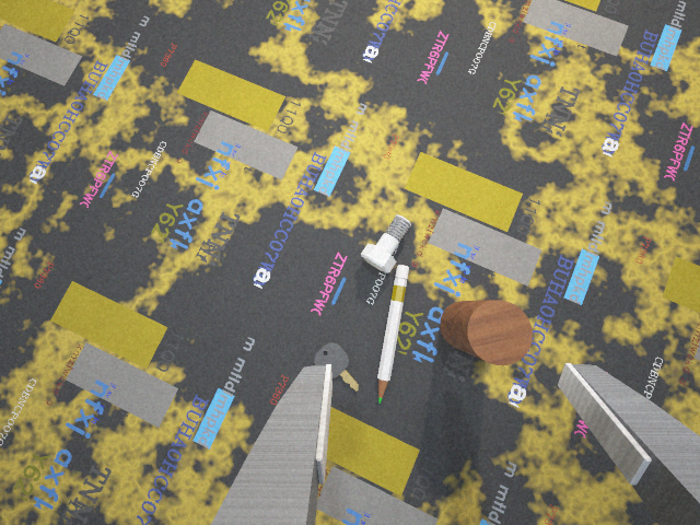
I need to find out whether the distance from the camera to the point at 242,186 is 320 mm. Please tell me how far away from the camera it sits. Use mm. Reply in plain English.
Approximately 293 mm.
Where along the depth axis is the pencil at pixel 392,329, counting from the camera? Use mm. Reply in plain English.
About 263 mm from the camera.
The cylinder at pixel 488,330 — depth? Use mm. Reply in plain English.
About 203 mm.
